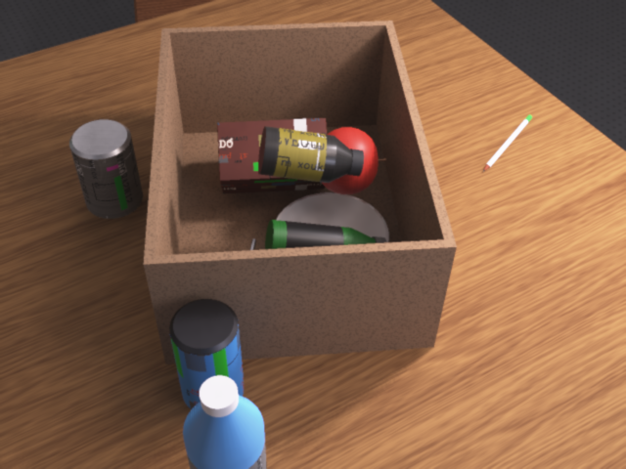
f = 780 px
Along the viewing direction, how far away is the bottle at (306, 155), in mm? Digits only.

848

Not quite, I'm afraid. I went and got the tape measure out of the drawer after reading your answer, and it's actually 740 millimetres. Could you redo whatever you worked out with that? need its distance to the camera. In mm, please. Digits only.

740

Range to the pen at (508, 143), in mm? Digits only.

971

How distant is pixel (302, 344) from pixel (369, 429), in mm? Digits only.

102

